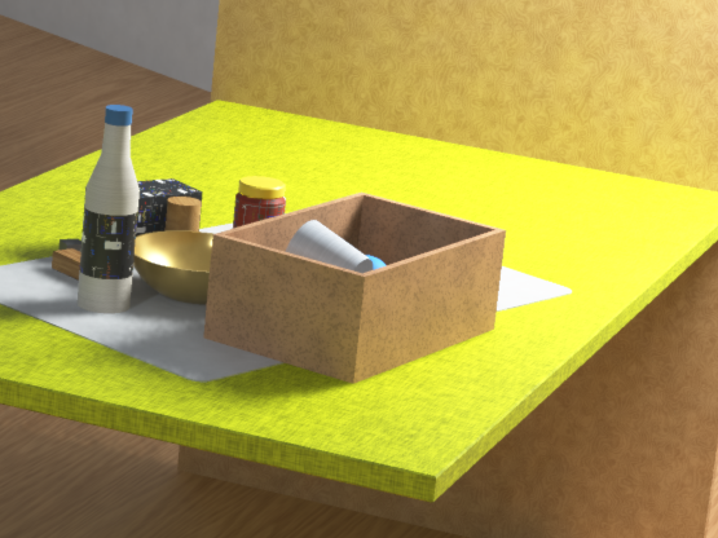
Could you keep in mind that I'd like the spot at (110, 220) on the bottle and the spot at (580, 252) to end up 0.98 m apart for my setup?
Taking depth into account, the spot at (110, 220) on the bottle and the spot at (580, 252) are 0.75 m apart.
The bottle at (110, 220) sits 3.08 m from the camera.
